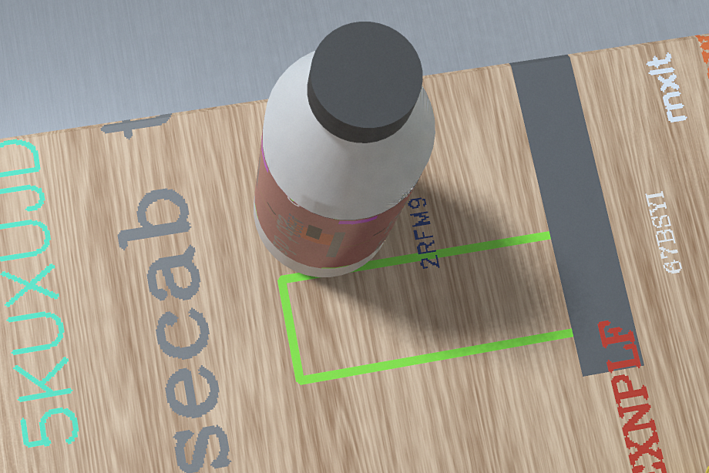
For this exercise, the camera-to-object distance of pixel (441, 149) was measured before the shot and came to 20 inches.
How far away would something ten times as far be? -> 200 inches.
